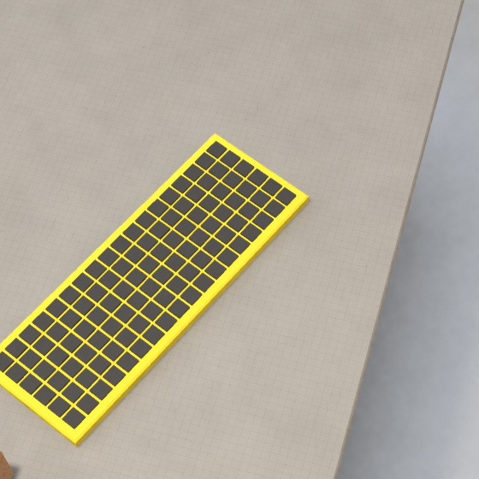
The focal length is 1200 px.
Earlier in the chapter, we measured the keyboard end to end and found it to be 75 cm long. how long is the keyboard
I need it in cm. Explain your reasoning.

True size ≈ 75.0 cm, as given
Answer: 75.0 cm
